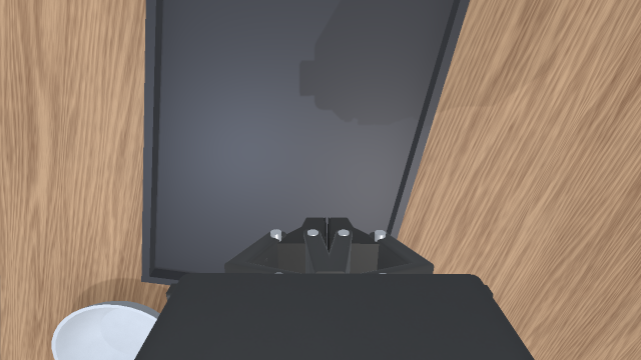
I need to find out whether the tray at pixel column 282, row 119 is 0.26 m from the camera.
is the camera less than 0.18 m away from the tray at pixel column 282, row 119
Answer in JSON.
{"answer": false}
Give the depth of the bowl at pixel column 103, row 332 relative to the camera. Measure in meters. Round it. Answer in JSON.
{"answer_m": 0.33}
